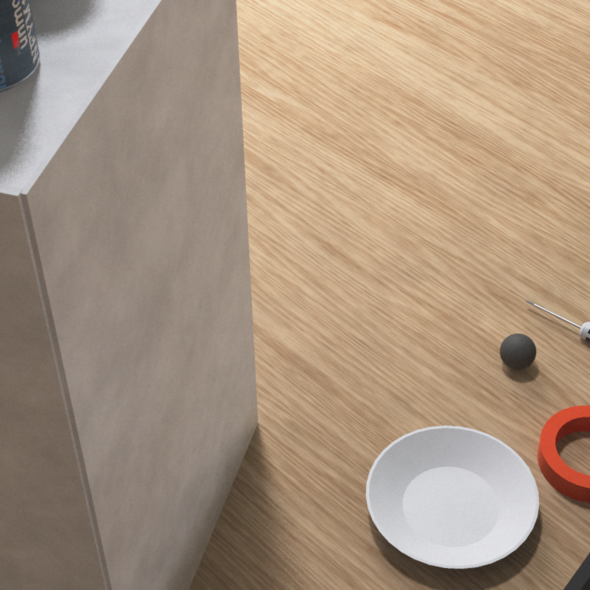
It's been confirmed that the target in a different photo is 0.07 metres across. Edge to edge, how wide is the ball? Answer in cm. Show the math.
Distance ≈ 136.3 cm
Edge pixels: (499, 351), (535, 351)
Apparent size = 535 − 499 = 36 px
Focal length ≈ 1260 px
Actual size = distance × apparent size ÷ focal length = 136.3 × 36 ÷ 1260 = 3.9 cm
